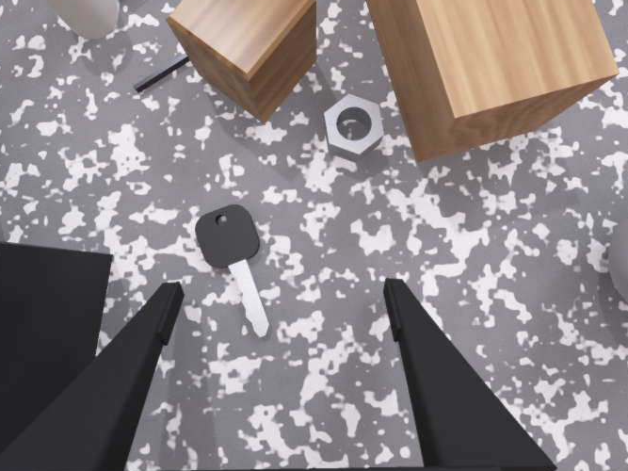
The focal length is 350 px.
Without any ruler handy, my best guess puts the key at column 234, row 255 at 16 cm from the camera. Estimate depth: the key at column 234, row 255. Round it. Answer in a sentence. The range from the camera to the key at column 234, row 255 is 13 cm.
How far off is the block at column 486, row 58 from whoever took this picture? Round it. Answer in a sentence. In camera coordinates, the block at column 486, row 58 has a depth of 10 cm.
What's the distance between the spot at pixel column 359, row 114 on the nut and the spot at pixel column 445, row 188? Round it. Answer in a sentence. The vector from the spot at pixel column 359, row 114 on the nut to the spot at pixel column 445, row 188 has a length of 4 cm.
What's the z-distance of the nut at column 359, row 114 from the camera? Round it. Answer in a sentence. The distance from the camera to the nut at column 359, row 114 is 13 cm.
